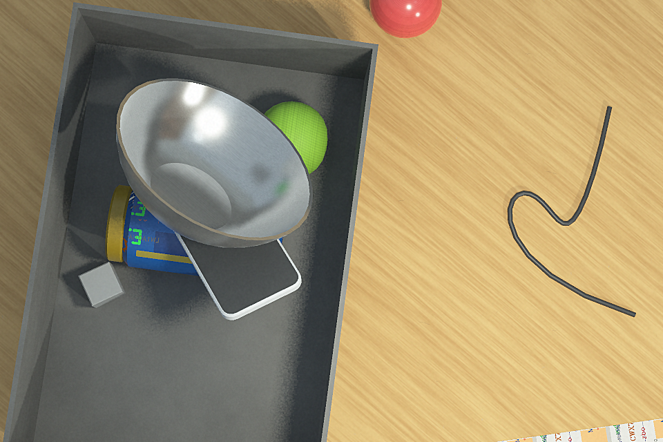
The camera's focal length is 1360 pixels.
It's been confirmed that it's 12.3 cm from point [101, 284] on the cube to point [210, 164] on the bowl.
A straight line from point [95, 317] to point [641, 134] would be 44.2 cm long.
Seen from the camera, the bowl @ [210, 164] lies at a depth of 97.3 cm.
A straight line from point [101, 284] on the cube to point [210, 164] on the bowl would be 12.3 cm long.
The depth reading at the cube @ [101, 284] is 100 cm.
